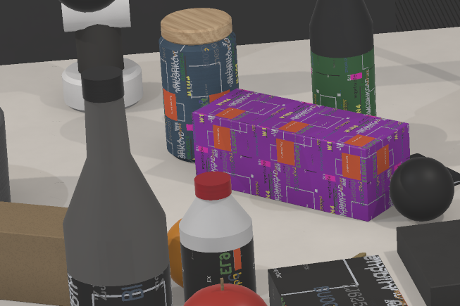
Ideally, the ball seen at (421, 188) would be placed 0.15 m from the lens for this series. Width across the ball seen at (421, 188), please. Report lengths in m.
0.06 m
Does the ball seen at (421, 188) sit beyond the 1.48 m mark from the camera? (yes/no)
yes
